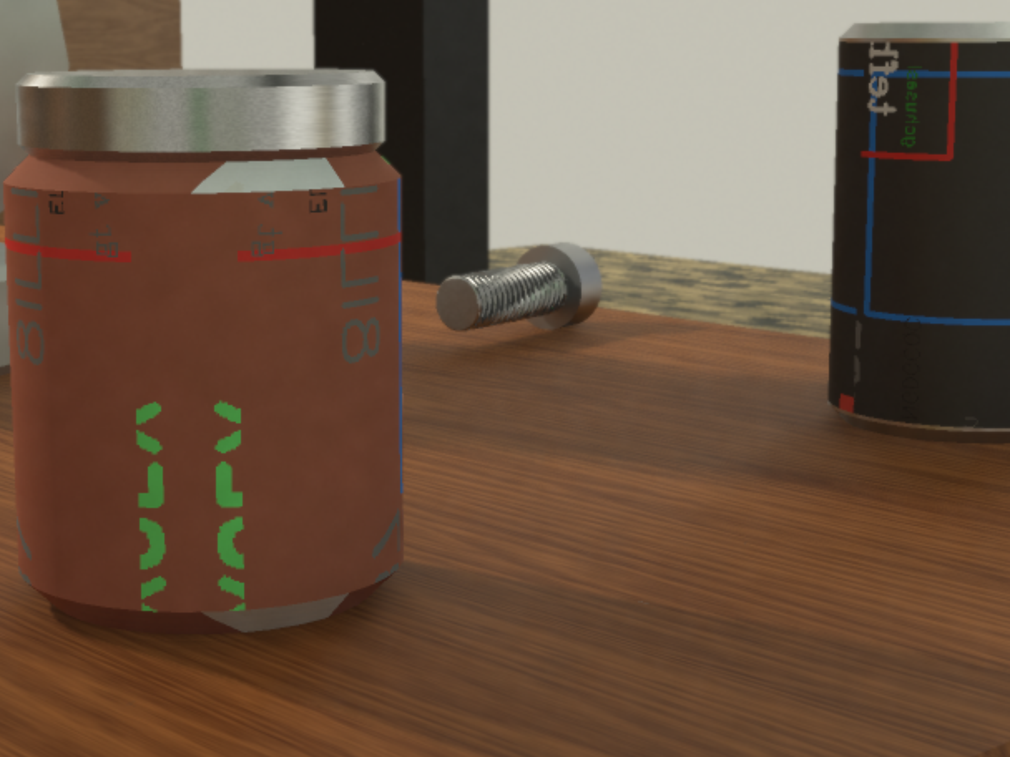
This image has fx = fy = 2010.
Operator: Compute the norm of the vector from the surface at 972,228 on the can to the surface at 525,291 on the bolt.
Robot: about 21.9 cm
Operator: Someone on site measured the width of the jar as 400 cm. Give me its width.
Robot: About 7.2 cm, going by the photo. Is 400 cm a typo?
